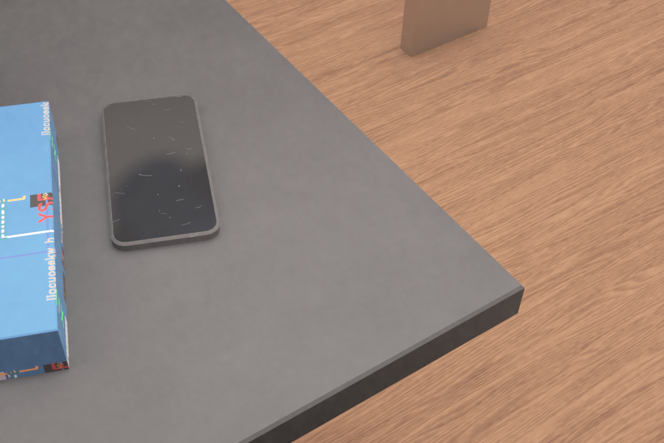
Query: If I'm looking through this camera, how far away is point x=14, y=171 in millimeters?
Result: Approx. 601 mm.
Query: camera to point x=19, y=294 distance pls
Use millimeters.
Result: Approx. 531 mm.
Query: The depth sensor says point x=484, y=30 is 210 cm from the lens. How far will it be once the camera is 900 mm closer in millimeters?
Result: 1200 mm.
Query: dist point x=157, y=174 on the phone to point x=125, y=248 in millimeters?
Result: Approx. 66 mm.
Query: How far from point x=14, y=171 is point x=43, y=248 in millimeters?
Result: Approx. 73 mm.
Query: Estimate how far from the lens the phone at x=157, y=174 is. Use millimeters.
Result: Approx. 639 mm.
